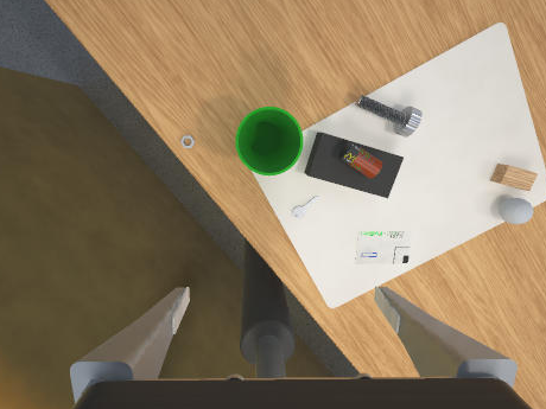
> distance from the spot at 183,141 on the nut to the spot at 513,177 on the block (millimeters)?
I get 471 mm.
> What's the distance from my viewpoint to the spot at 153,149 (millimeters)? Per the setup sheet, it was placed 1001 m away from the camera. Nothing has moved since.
About 1001 mm, going by the photo. Is 1001 m a typo?
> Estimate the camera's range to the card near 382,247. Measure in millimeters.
466 mm.
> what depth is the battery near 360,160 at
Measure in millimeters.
I'd estimate 372 mm.
